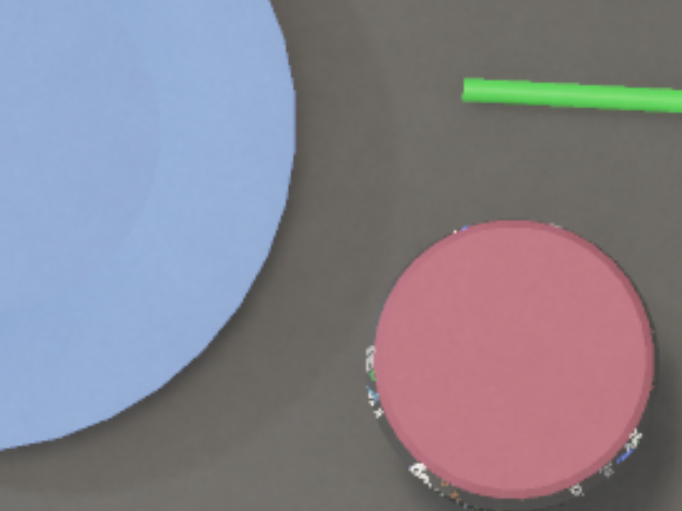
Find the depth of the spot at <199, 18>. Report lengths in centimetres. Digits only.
62

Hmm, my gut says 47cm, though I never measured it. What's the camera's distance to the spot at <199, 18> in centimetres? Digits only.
62

